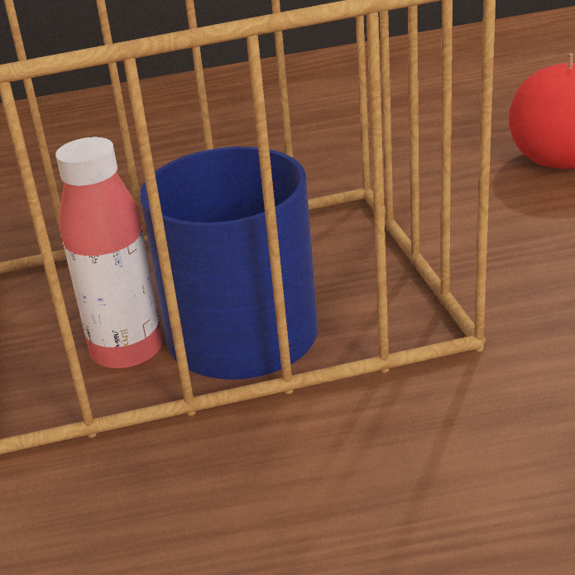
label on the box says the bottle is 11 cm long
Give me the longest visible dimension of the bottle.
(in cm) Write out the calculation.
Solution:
Physical size ≈ 11.0 cm, as given
There's nothing to calculate: the length is 11.0 cm.
